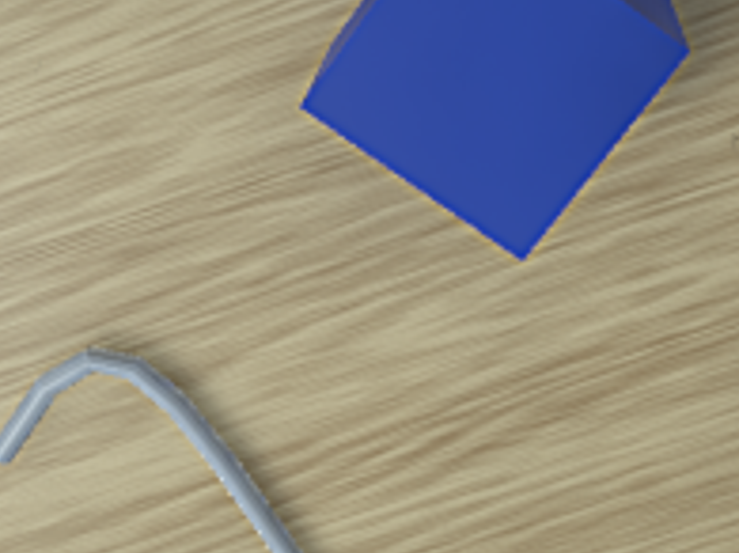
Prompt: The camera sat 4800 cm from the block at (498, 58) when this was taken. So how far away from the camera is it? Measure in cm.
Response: I think there's been a mix-up: it looks like 20.8 cm, not 4800 cm.

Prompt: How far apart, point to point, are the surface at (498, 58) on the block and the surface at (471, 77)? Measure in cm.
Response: ~0.4 cm

